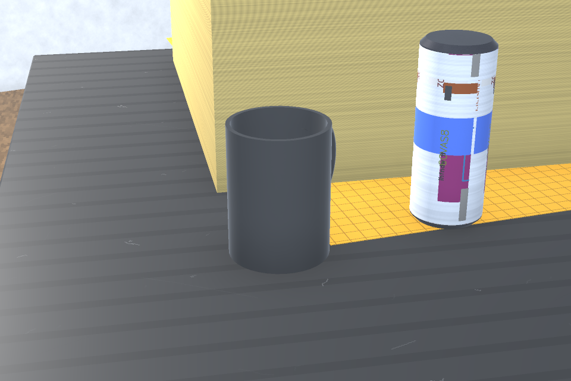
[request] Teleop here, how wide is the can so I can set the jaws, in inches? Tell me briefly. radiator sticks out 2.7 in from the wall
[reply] Close to 2 in.
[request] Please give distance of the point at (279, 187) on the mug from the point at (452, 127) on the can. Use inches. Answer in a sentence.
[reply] It comes to 5.3 in.
